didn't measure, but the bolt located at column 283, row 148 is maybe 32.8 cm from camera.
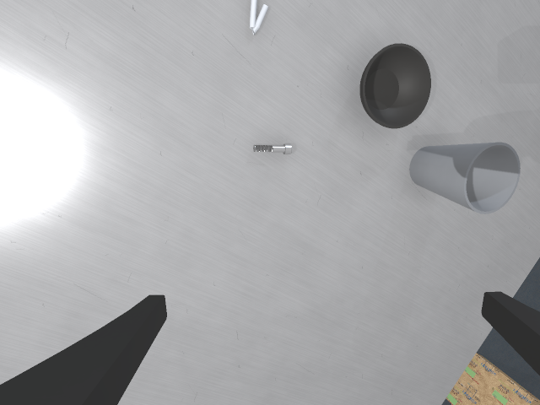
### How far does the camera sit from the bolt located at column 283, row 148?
Looks like 37 cm.

